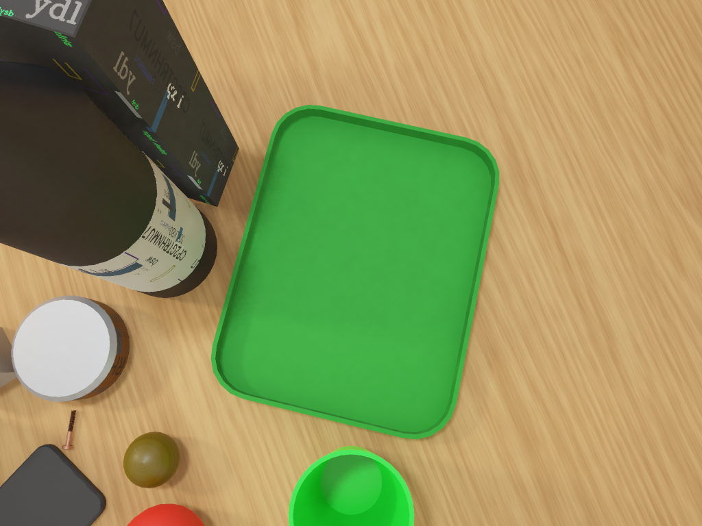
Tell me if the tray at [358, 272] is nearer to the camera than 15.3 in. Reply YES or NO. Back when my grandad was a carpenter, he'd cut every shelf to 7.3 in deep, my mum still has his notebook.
NO
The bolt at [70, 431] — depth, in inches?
18 in
